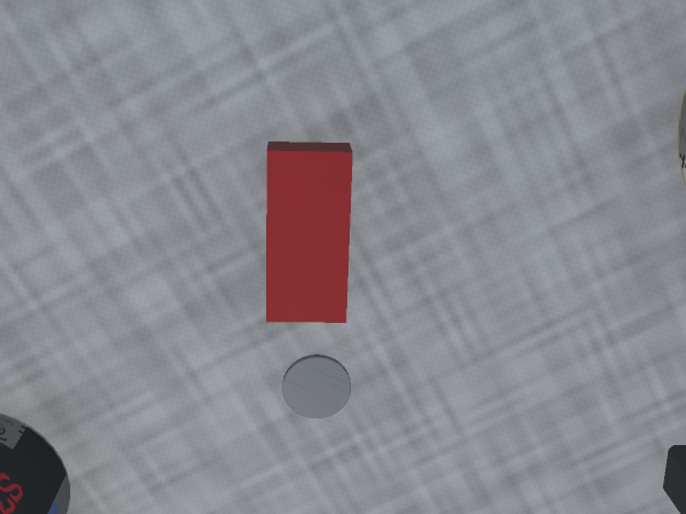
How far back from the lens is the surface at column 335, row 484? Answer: roughly 9.6 inches
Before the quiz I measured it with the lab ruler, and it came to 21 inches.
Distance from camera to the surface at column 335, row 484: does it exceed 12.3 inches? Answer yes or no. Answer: yes
